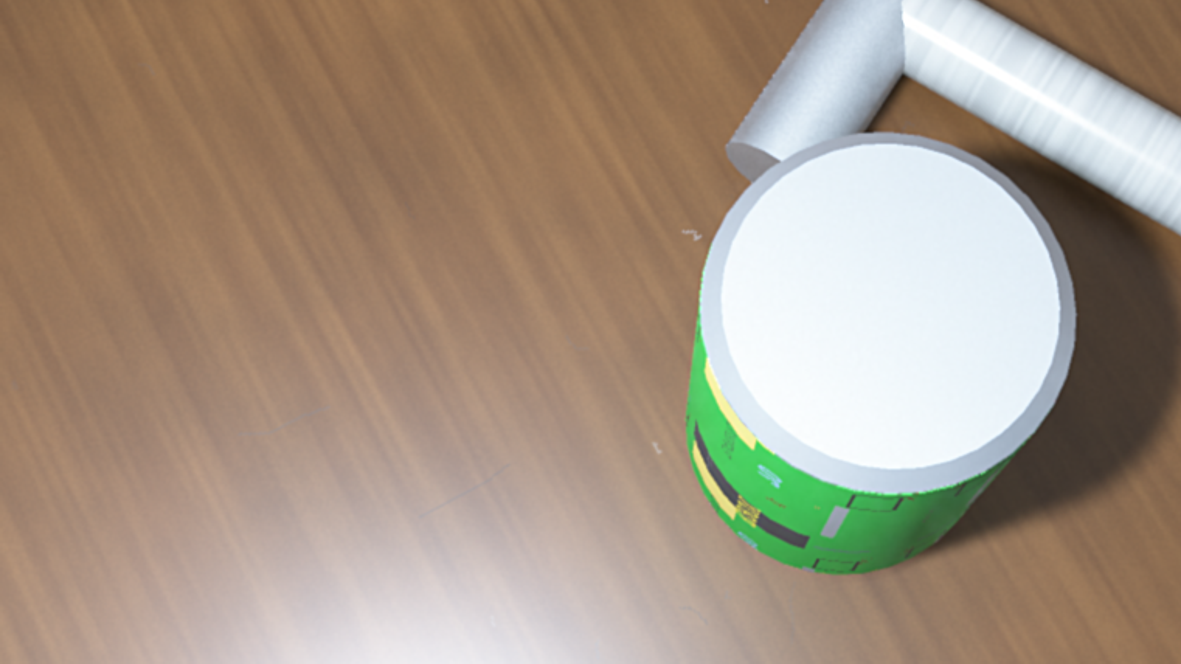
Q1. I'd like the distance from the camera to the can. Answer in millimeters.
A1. 396

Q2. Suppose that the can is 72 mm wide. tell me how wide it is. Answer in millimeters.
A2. 72

